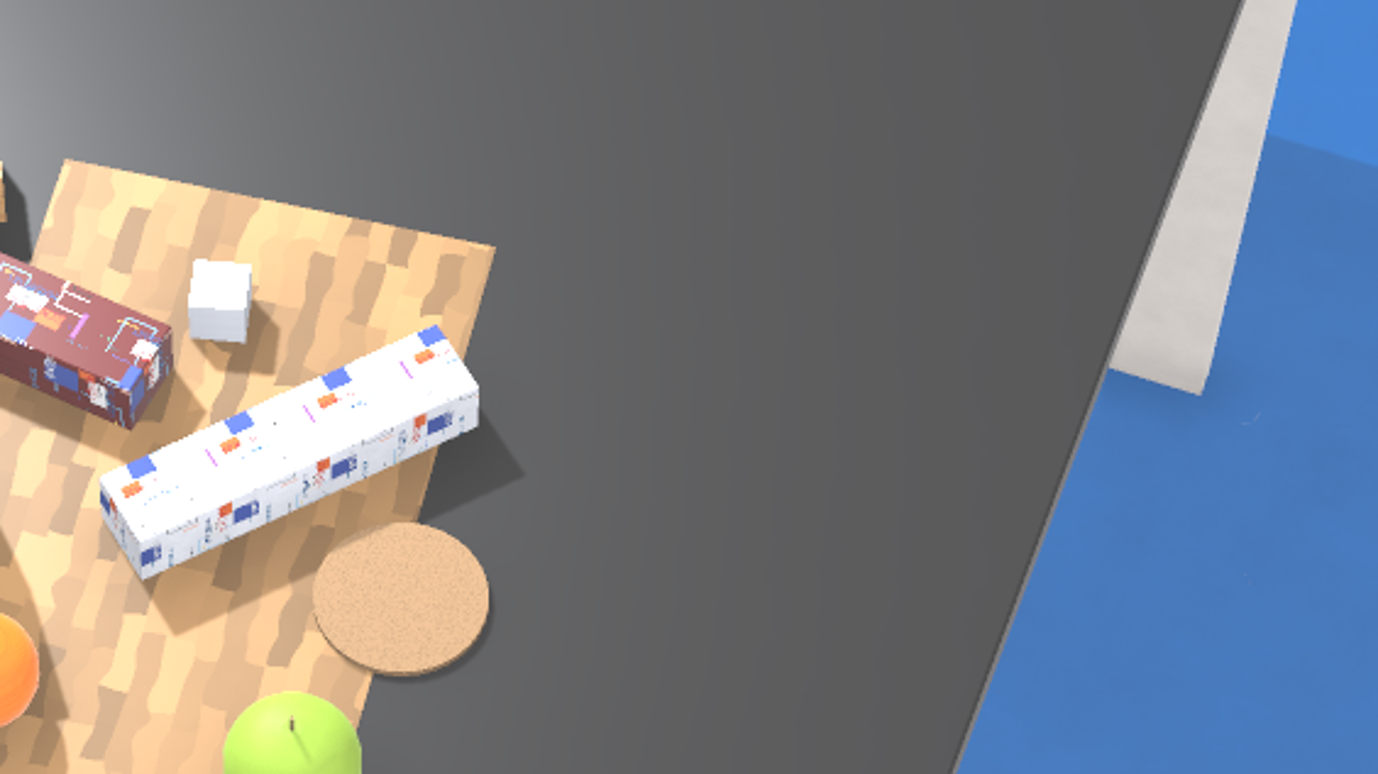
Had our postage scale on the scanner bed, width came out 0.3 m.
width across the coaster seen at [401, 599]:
0.09 m
